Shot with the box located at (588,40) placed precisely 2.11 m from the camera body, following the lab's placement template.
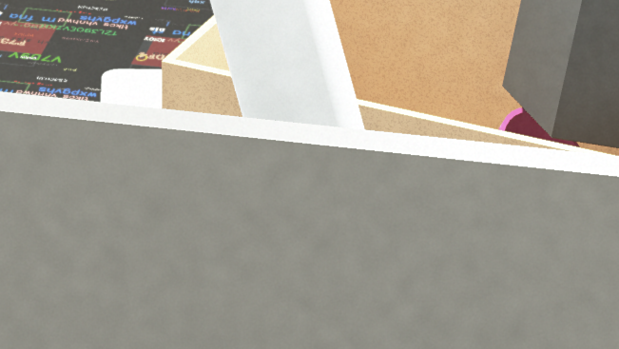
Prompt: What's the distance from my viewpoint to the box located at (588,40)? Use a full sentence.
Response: The box located at (588,40) has a depth from the camera of 2.11 m.

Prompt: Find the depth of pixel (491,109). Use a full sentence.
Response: The distance from the camera to pixel (491,109) is 2.27 m.

